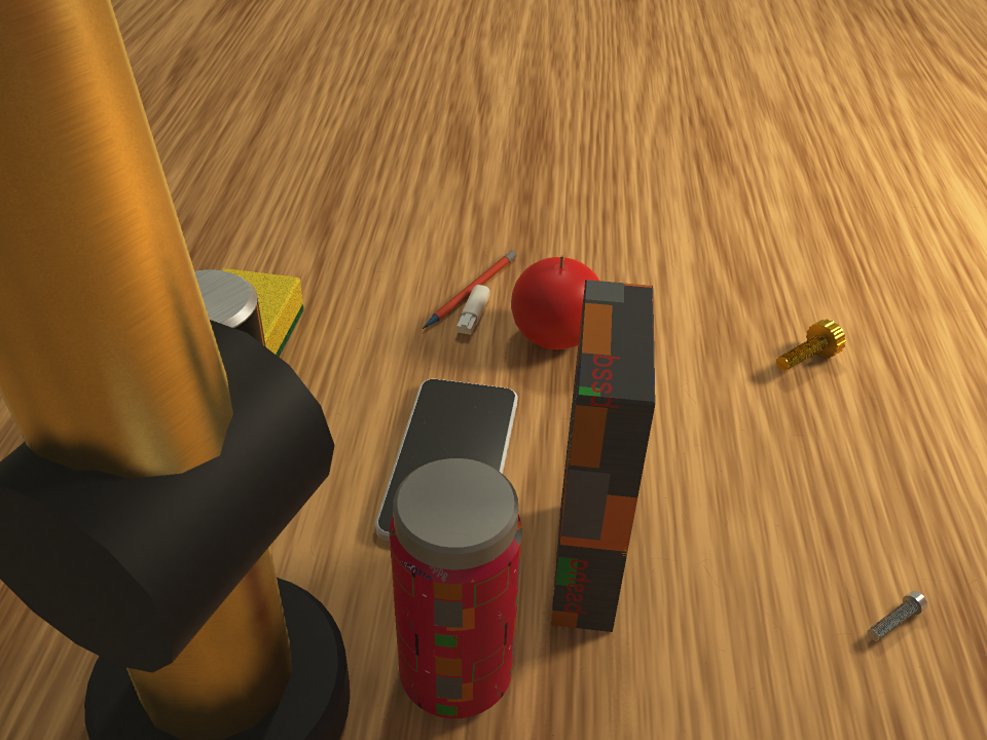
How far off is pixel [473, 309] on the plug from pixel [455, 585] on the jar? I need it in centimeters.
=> Approximately 35.8cm
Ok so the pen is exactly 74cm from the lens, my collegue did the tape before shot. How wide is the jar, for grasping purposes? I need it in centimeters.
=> Approximately 5.5cm
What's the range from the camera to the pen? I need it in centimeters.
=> 74cm
